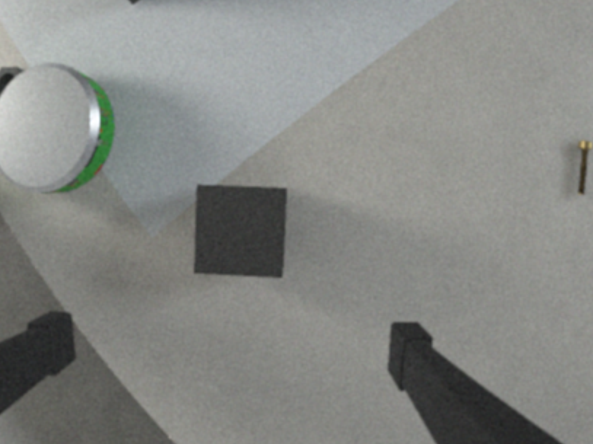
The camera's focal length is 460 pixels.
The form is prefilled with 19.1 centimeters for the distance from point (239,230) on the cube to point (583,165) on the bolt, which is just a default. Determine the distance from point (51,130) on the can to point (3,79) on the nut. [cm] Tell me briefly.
They're about 8.1 centimeters apart.
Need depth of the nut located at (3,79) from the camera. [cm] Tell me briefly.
27.5 centimeters or so.
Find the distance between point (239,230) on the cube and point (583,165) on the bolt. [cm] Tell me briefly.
I get 24.6 centimeters.
